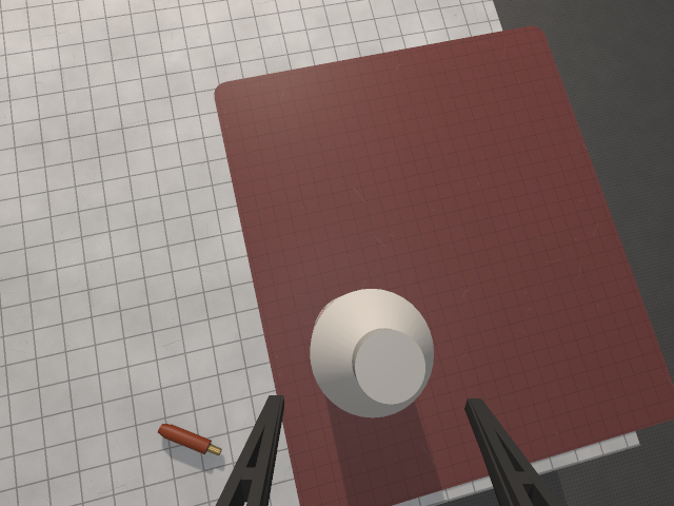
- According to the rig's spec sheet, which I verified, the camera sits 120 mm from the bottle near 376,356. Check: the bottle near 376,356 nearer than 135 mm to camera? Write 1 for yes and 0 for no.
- 1
